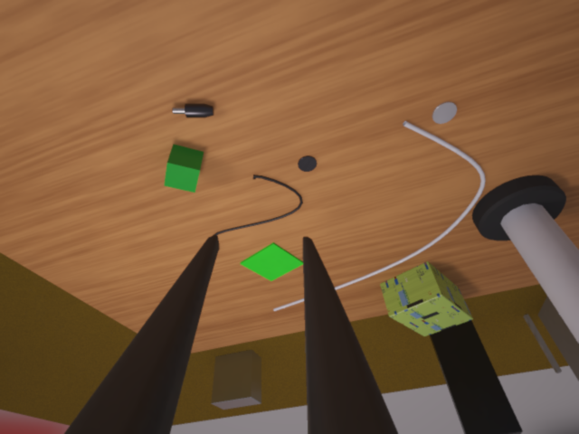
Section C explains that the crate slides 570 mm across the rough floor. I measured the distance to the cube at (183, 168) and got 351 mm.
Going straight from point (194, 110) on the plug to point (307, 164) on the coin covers 141 mm.
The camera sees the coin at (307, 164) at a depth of 396 mm.
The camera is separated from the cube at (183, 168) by 351 mm.
